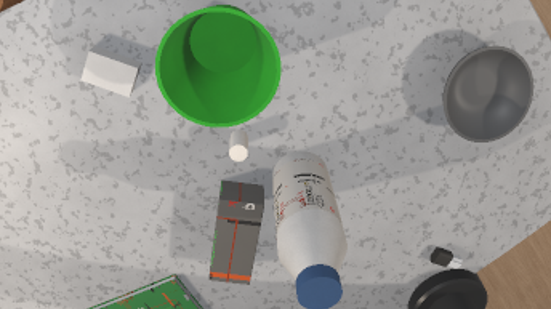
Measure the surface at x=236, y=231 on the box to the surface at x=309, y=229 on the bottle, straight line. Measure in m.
About 0.114 m.

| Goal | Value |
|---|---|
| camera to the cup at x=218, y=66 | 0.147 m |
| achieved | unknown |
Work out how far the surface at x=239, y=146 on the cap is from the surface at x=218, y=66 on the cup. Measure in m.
About 0.068 m.

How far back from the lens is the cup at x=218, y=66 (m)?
About 0.423 m.

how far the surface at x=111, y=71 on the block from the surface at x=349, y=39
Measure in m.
About 0.197 m.

